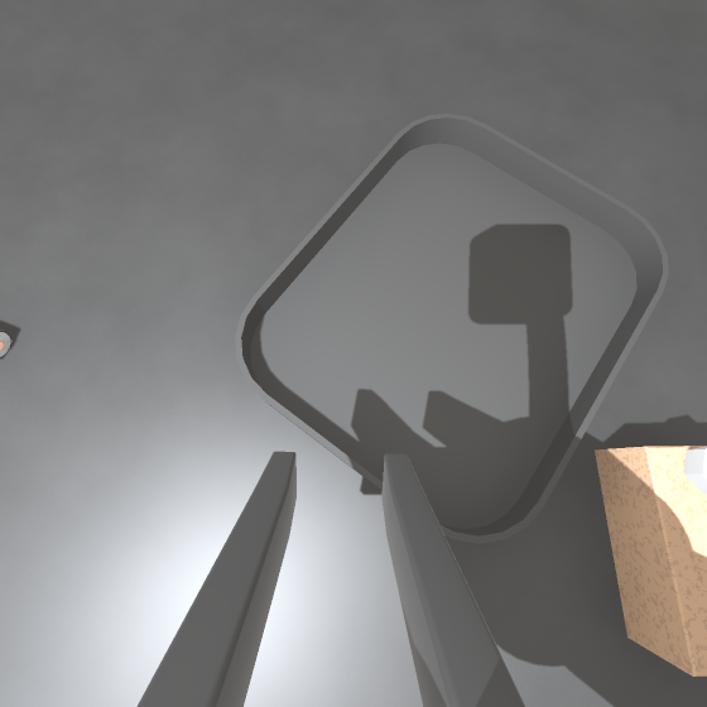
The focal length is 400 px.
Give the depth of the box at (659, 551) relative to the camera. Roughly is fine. 17 centimeters
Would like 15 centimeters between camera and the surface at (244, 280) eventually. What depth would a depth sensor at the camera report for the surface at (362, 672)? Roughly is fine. 19 centimeters
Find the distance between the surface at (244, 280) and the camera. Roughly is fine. 24 centimeters
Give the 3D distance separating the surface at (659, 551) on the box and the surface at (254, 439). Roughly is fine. 20 centimeters
